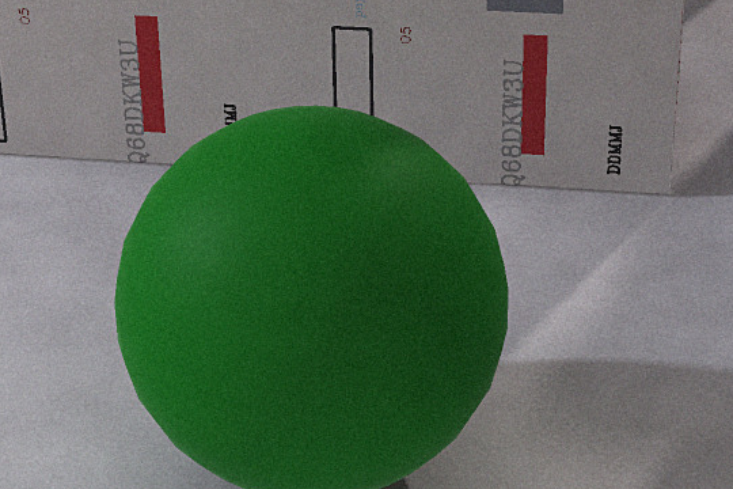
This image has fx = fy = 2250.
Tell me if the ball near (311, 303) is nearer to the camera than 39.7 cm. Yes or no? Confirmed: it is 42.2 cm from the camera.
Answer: No
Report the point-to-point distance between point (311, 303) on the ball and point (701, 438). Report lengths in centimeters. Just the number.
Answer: 11
